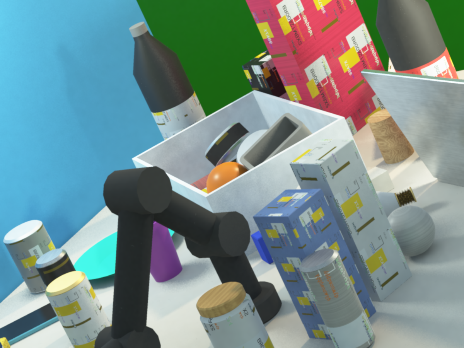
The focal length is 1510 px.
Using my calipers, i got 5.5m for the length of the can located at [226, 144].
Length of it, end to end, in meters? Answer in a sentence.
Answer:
About 0.08m, going by the photo. Is 5.5m a typo?
